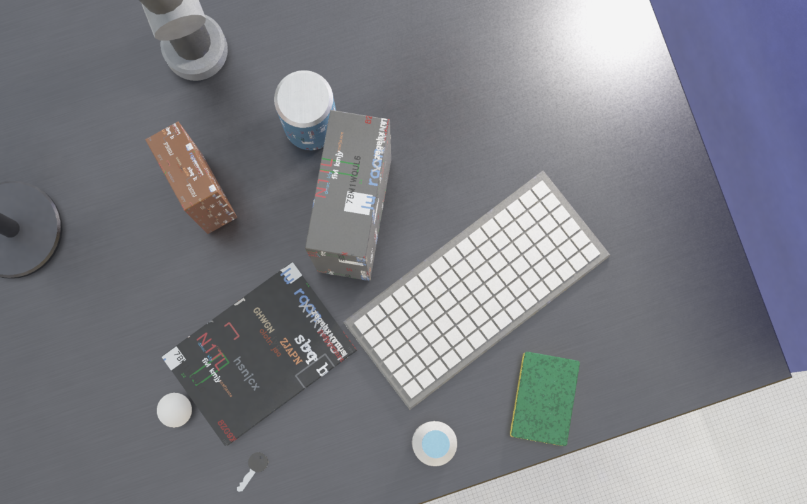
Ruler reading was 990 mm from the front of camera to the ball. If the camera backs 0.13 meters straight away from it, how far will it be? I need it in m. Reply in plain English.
That would be 1.12 meters.
